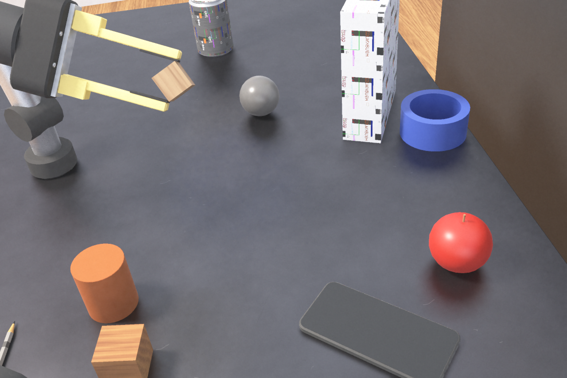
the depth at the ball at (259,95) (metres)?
0.961 m

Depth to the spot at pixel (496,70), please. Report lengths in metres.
1.298 m

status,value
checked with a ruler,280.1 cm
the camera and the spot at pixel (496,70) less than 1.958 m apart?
no

